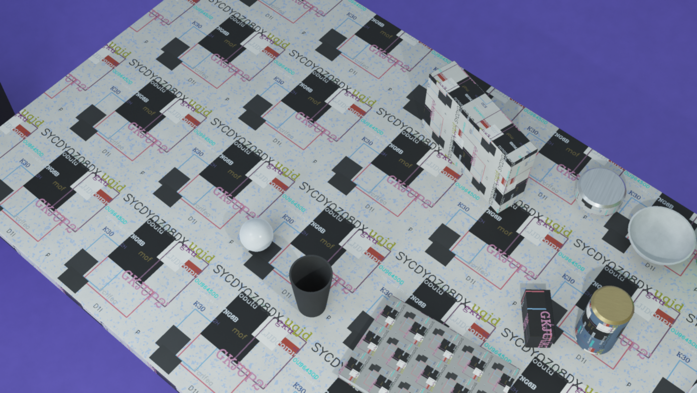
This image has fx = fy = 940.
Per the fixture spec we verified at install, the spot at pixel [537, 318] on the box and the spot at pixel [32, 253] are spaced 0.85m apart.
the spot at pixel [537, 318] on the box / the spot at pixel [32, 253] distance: 0.85m.
